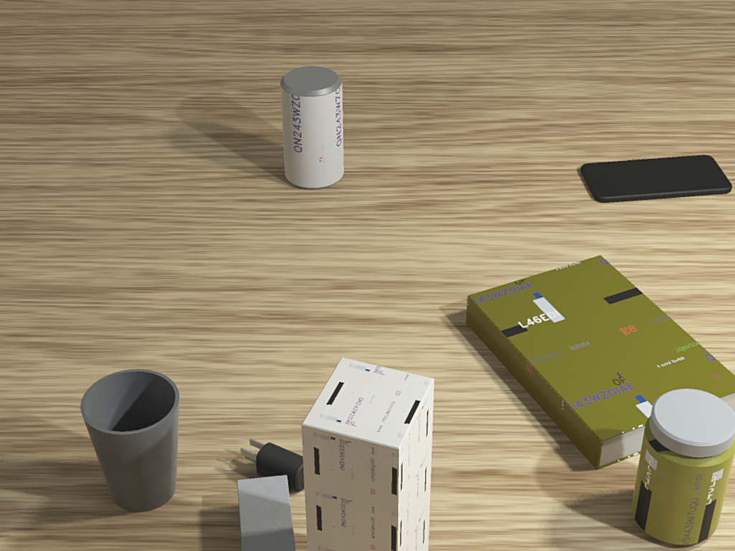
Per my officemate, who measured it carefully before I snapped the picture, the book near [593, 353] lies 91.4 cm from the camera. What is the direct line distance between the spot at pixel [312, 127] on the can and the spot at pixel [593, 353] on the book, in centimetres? About 34.6 cm.
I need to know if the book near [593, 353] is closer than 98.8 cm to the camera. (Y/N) Y.
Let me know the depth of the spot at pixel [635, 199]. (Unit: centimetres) About 113 cm.
